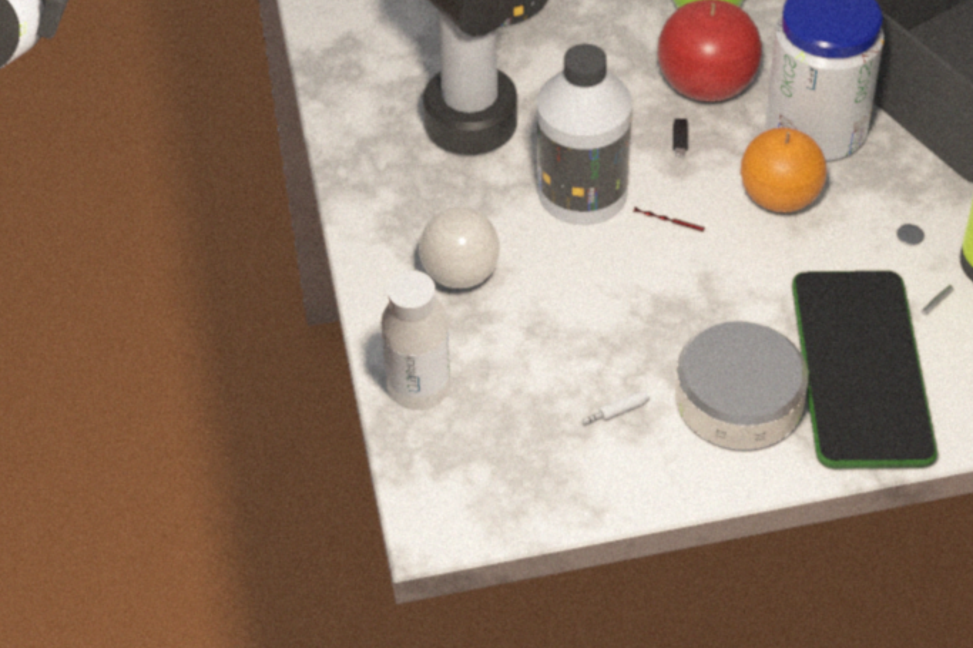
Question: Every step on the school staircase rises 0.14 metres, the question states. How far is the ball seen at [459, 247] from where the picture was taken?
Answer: about 1.3 metres

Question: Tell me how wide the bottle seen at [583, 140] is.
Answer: about 0.06 metres

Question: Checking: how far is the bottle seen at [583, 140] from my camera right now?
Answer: about 1.31 metres

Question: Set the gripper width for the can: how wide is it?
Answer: about 0.08 metres

